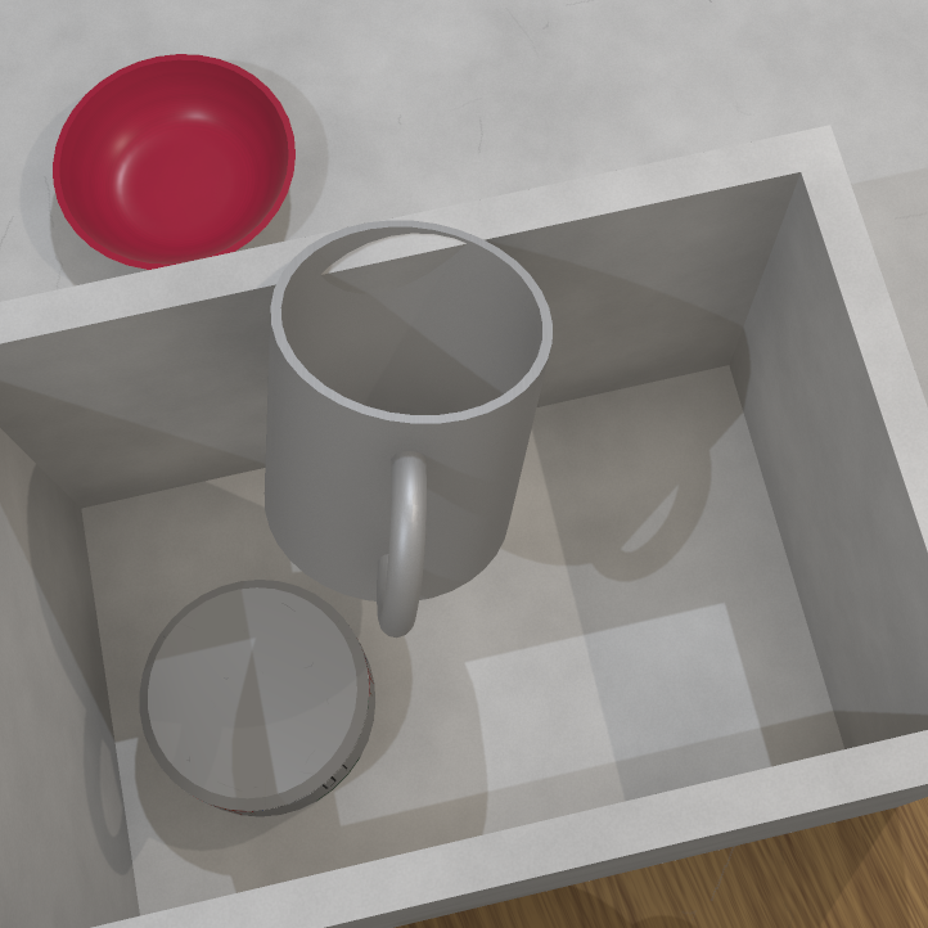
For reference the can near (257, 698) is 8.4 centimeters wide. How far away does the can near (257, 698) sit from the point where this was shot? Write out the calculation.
Real size ≈ 8.4 cm (as stated)
Endpoints: (174, 782), (340, 616)
Apparent size = √((340 - 174)² + (782 - 616)²) = 235 px
Focal length ≈ 1510 px
Depth = focal length × real size / apparent size = 1510 × 8.4 / 235 = 54.0 cm
